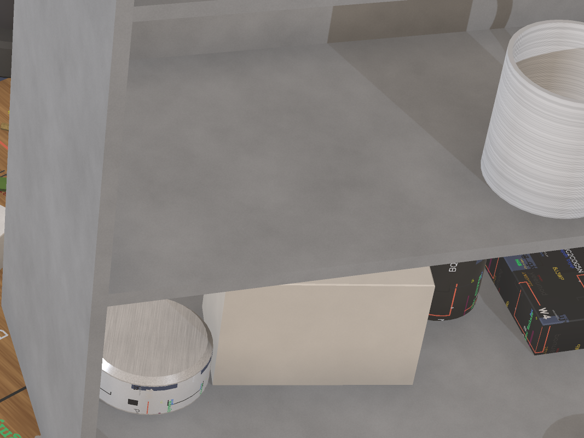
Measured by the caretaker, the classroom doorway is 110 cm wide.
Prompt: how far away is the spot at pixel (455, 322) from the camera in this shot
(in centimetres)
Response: 141.4 cm

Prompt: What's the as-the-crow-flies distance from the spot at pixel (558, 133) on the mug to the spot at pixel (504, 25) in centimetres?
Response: 20.8 cm

